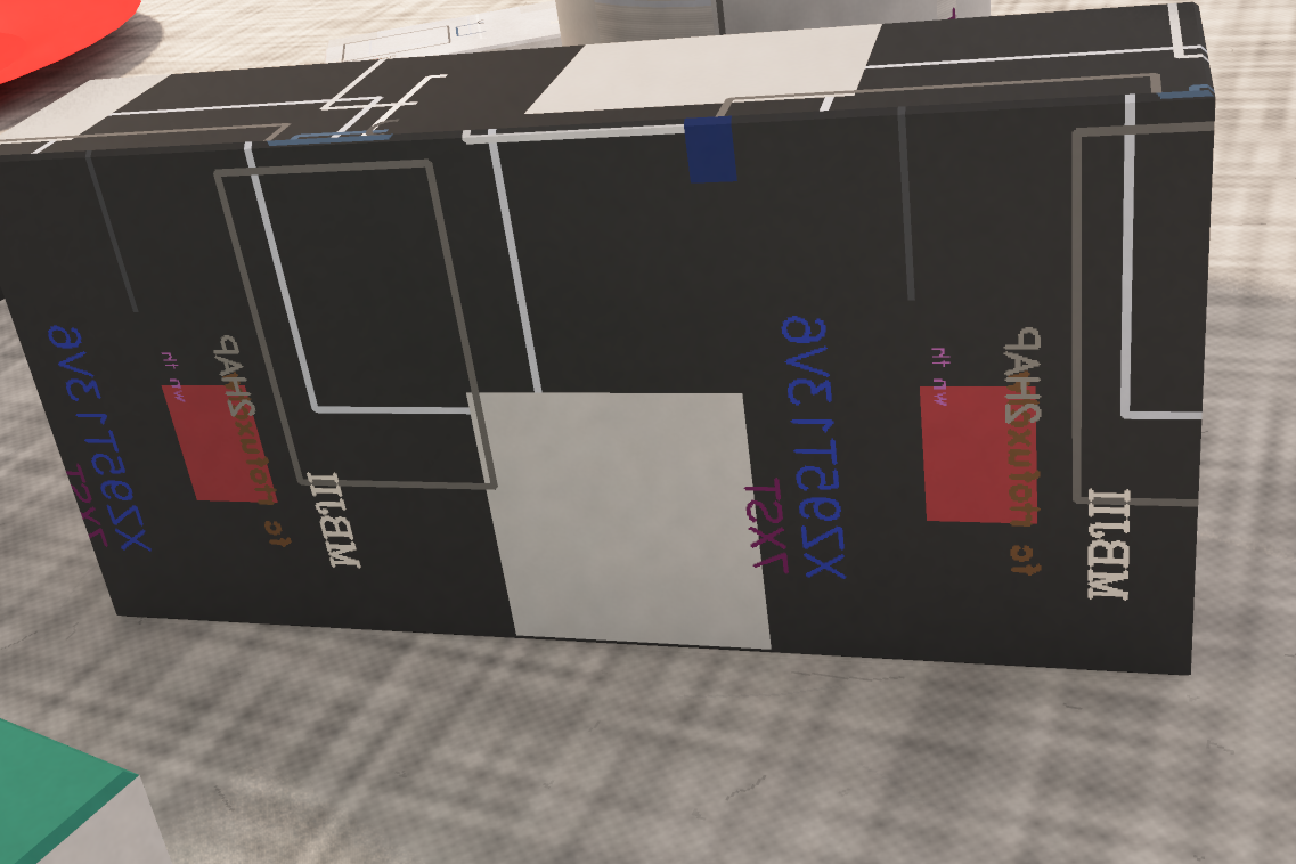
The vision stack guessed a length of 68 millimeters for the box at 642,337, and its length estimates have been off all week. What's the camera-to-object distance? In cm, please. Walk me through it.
Actual size ~ 18.1 cm
Opposite edges: (2, 287), (1204, 339)
Apparent size = sqrt((1204 - 2)**2 + (339 - 287)**2) = 1203 px
Focal length ~ 1580 px
Distance from the camera = focal length * actual size / apparent size = 1580 * 18.1 / 1203 = 23.8 cm
